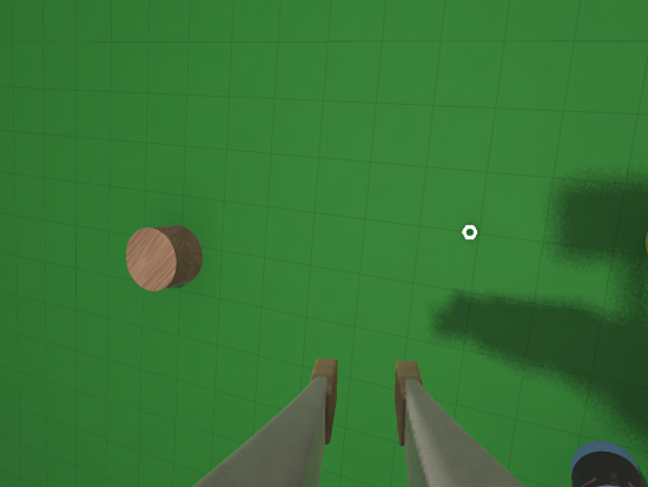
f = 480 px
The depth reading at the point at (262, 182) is 43.2 cm.
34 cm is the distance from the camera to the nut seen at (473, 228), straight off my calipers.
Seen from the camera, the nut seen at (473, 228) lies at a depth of 34 cm.
